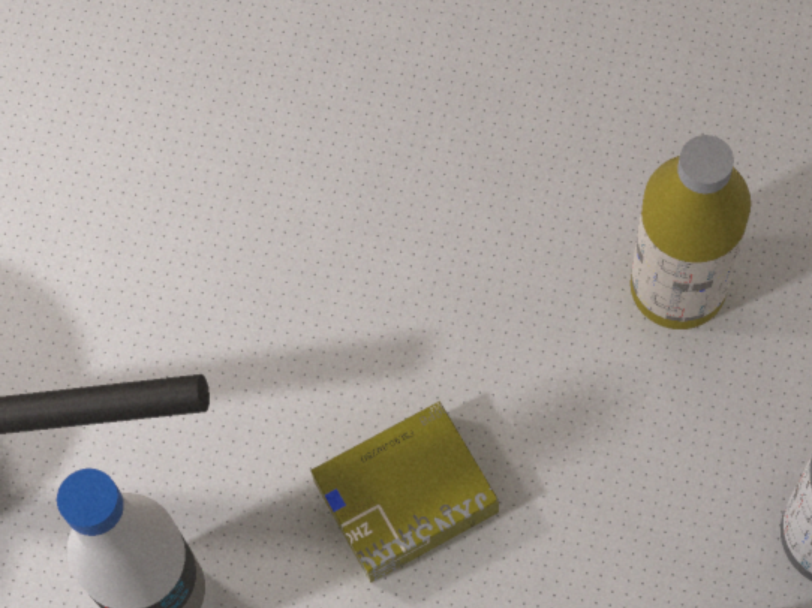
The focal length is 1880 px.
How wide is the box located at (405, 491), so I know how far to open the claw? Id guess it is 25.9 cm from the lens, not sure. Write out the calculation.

Distance ≈ 113.7 cm
Edge pixels: (340, 526), (471, 454)
Apparent span = √((471 − 340)² + (526 − 454)²) = 149 px
Physical span = distance × apparent span ÷ focal length = 113.7 × 149 ÷ 1880 = 9.0 cm
